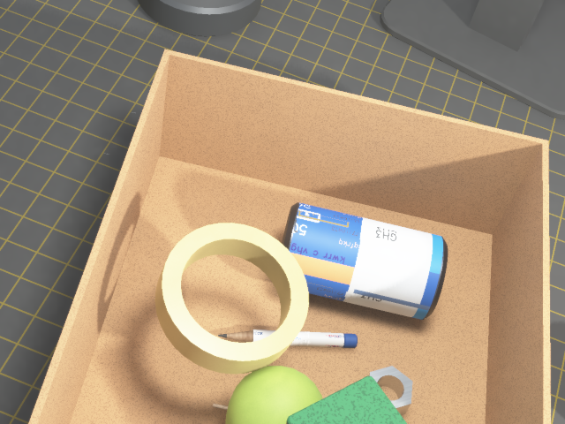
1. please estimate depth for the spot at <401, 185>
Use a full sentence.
Along the camera's viewing axis, the spot at <401, 185> is 81.4 cm out.
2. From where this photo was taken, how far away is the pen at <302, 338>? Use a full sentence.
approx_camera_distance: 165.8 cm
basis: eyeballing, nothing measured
The camera is separated from the pen at <302, 338> by 73.6 cm.
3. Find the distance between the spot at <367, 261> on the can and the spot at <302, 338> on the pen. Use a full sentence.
The vector from the spot at <367, 261> on the can to the spot at <302, 338> on the pen has a length of 7.6 cm.
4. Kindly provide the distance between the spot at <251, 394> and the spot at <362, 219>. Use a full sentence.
A string stretched from the spot at <251, 394> to the spot at <362, 219> would measure 17.7 cm.
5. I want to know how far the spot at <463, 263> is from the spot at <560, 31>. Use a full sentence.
The segment joining the spot at <463, 263> and the spot at <560, 31> has a length of 33.2 cm.
